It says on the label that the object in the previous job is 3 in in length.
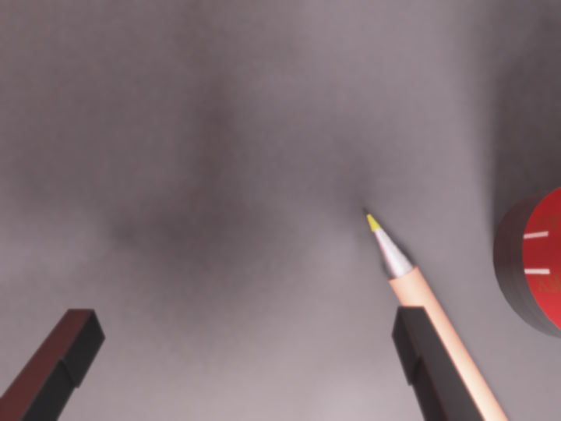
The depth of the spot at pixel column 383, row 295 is 5 in.
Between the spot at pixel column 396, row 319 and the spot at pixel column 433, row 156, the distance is 3 in.
